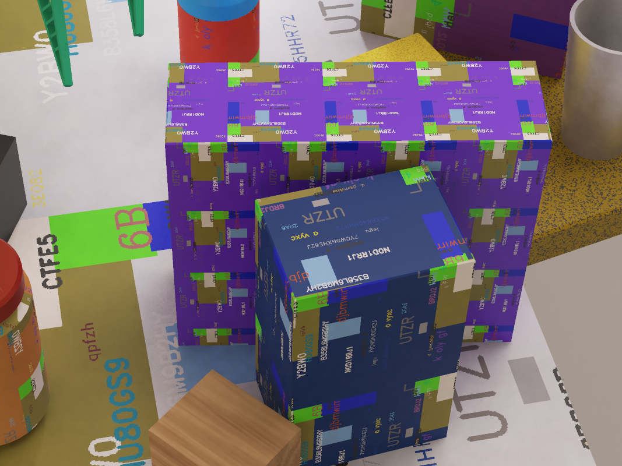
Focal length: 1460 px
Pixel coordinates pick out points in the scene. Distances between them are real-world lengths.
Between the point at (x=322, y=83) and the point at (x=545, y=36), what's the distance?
0.29 m or so.
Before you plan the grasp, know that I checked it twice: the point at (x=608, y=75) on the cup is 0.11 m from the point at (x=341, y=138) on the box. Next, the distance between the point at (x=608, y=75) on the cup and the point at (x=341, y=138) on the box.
The answer is 0.11 m.
